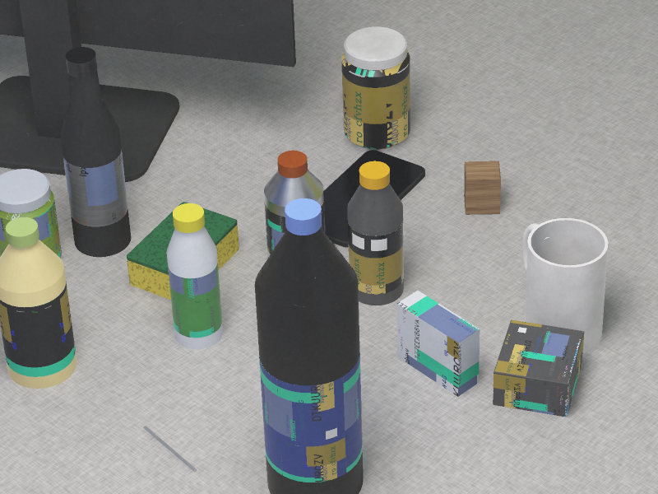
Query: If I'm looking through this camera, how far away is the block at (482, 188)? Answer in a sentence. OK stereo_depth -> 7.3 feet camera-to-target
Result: Seen from the camera, the block at (482, 188) lies at a depth of 7.3 feet.
